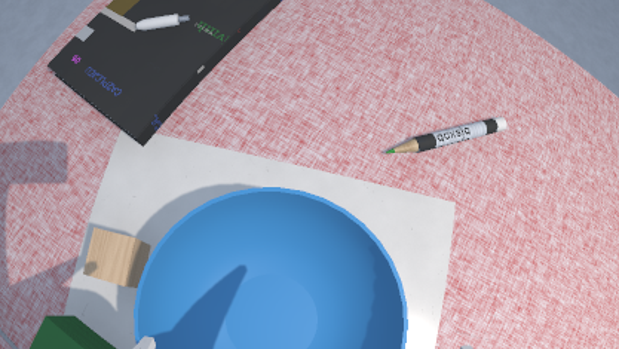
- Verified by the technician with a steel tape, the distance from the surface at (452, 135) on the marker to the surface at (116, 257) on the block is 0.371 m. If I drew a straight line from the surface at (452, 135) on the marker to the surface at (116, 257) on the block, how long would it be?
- 0.371 m.
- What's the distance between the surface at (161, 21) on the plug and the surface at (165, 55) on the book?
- Approx. 0.046 m.
